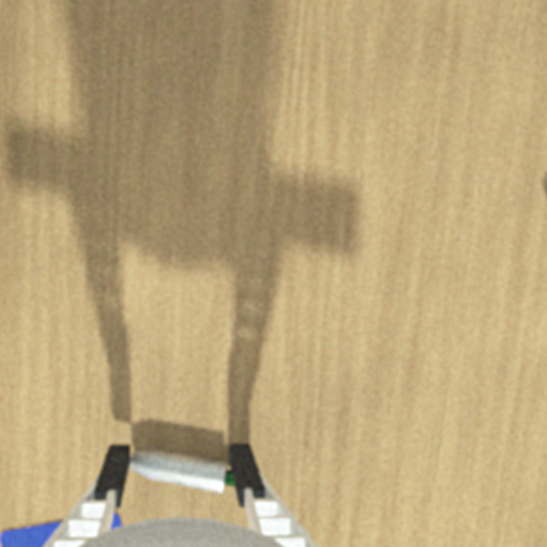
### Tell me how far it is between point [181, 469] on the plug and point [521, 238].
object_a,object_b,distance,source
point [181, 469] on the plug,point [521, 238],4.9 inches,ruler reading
4.9 inches

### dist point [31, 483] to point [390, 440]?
5 inches

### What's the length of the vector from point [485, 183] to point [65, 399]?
6 inches

